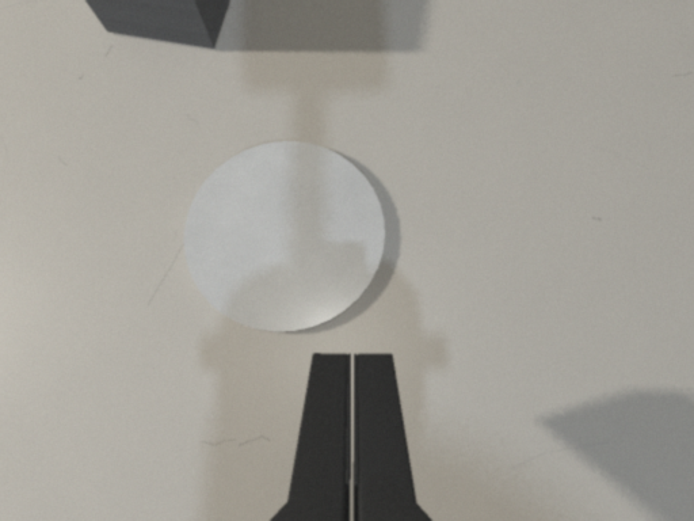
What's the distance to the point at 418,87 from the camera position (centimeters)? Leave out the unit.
19.9
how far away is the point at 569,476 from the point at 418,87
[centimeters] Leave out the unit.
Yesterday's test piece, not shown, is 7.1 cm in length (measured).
18
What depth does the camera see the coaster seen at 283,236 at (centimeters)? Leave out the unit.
17.5
